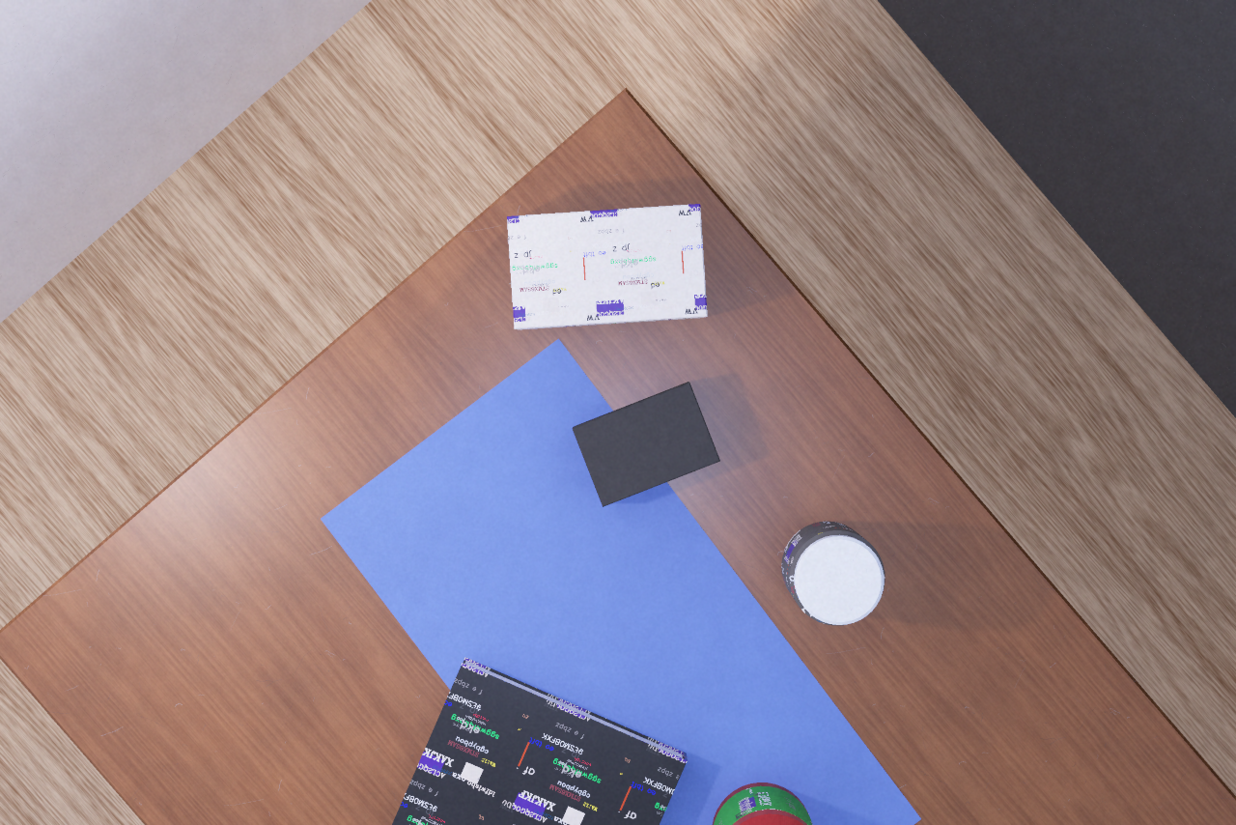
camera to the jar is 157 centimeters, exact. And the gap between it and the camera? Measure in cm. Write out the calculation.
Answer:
Depth = 157.0 cm (from the question)
So the depth is 157.0 cm.
